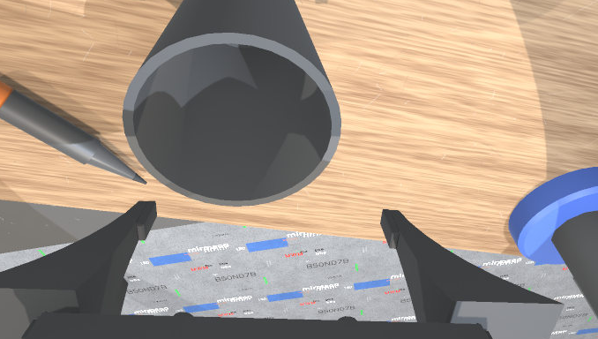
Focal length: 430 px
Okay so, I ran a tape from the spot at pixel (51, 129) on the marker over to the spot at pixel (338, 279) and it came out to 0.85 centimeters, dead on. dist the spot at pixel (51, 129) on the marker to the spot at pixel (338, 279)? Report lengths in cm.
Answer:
I think there's been a mix-up: it looks like 151 centimeters, not 0.85 centimeters.
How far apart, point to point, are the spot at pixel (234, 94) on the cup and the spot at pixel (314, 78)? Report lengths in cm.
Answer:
My estimate is 8 centimeters.
